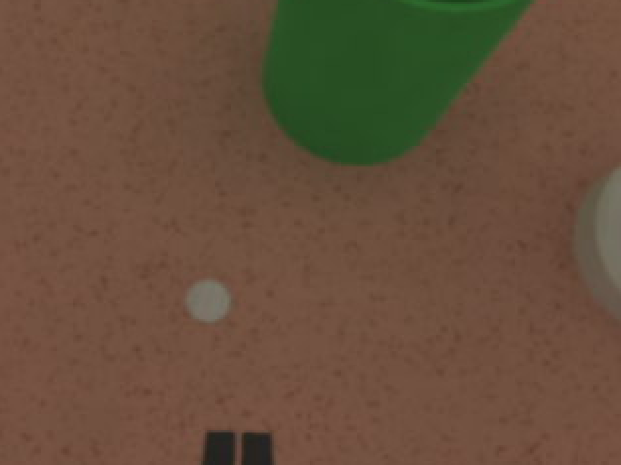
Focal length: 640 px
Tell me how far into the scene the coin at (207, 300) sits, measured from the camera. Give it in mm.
281
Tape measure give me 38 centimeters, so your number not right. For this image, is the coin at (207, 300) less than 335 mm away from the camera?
no
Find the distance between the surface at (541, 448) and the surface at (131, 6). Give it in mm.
387
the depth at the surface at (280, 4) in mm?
359
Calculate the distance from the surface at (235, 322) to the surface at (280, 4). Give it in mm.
181
